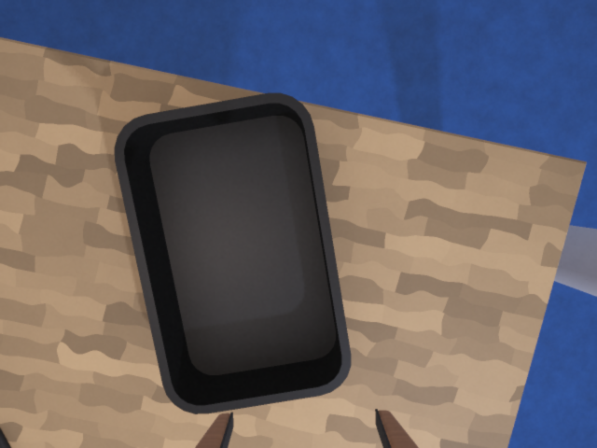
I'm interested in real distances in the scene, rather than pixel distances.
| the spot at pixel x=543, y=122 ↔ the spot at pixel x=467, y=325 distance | 44.6 inches |
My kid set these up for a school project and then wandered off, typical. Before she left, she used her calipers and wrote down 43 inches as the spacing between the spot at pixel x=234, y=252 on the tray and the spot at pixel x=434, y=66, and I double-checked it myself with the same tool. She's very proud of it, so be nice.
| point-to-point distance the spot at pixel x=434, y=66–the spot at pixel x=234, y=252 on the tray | 43 inches |
